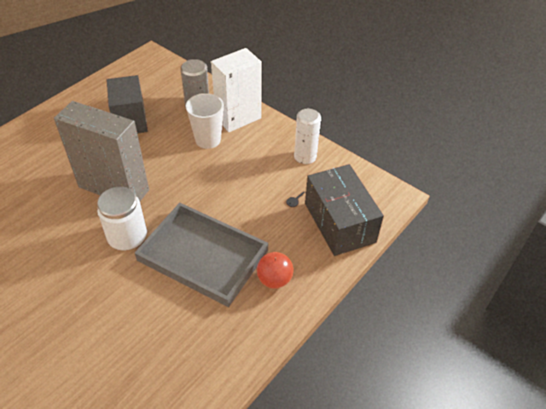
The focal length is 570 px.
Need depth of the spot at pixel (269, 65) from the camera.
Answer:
roughly 3.156 metres
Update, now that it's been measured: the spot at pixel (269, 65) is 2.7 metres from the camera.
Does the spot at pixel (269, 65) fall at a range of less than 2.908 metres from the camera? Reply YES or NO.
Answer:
YES
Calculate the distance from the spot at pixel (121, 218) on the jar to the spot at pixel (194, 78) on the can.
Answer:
roughly 0.387 metres
